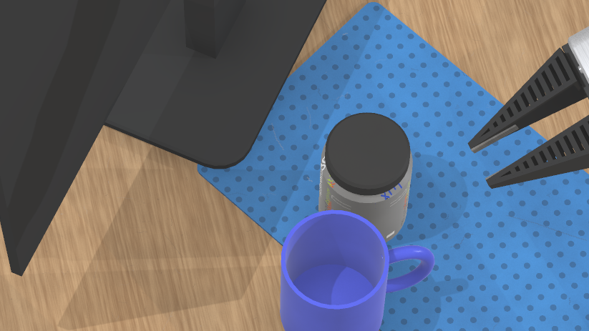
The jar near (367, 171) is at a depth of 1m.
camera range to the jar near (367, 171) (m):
1
